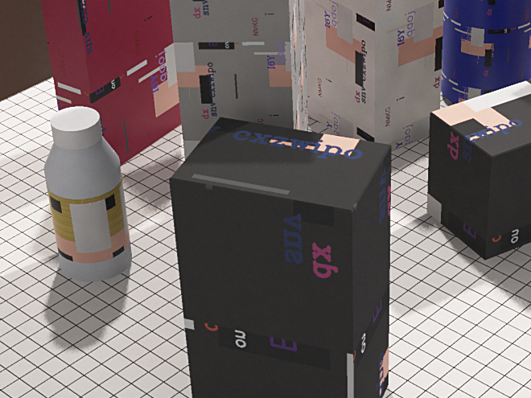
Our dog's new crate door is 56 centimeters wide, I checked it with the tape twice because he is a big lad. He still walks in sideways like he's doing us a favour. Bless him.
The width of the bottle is 4.6 centimeters.
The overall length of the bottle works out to 11.5 centimeters.
